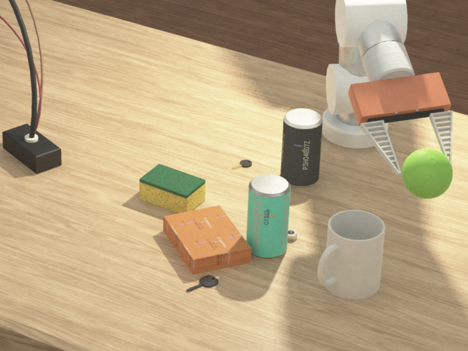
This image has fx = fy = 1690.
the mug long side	0.14 metres
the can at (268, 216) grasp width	0.06 metres
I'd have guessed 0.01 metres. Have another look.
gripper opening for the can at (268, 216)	0.06 metres
